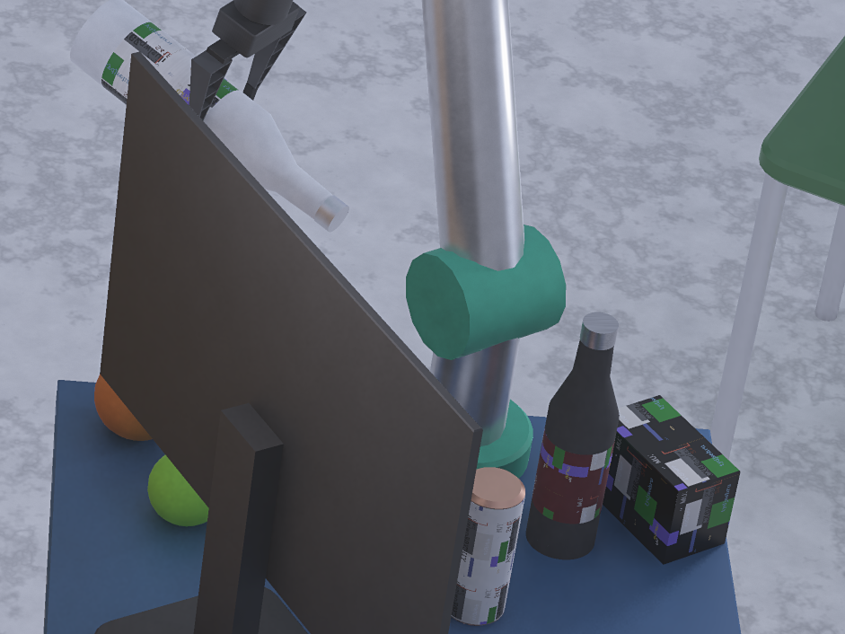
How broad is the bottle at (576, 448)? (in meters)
0.06

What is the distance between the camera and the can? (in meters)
3.39

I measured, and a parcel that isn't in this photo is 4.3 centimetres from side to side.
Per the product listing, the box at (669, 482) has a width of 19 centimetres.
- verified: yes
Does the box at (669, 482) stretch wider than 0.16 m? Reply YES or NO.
YES

